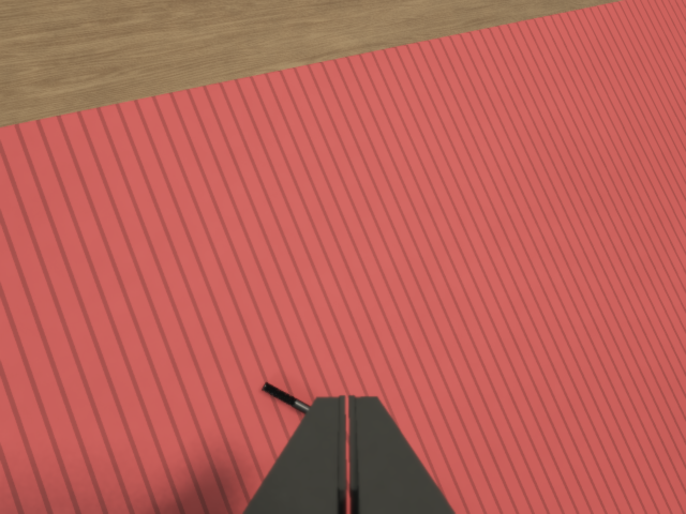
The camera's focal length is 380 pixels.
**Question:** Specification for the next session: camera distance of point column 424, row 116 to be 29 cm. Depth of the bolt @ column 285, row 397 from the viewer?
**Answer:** 19.4 cm, roughly.

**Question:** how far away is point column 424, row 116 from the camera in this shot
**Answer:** Looks like 25.7 cm.

